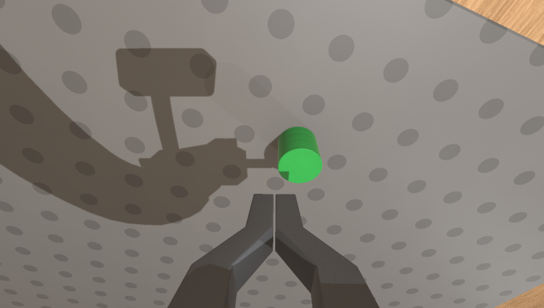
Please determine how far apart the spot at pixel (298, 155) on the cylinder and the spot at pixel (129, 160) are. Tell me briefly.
Approximately 18.5 centimeters.
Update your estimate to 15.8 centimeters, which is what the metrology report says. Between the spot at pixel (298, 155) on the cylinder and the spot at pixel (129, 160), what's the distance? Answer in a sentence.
It's 15.8 centimeters.
